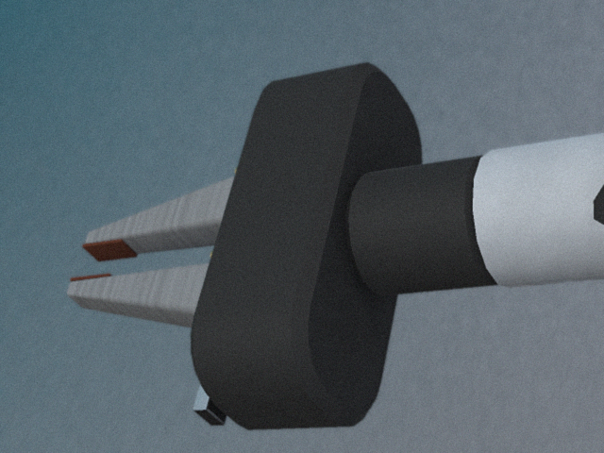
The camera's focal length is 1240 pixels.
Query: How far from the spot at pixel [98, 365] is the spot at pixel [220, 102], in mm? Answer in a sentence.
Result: A straight line from the spot at pixel [220, 102] to the spot at pixel [98, 365] would be 674 mm long.
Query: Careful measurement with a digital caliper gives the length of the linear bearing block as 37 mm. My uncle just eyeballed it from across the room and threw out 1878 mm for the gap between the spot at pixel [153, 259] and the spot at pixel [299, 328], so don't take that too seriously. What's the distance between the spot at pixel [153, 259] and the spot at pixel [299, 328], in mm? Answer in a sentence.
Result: Going straight from the spot at pixel [153, 259] to the spot at pixel [299, 328] covers 1763 mm.
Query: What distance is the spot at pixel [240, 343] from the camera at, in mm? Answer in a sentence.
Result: The spot at pixel [240, 343] is at a depth of 371 mm.
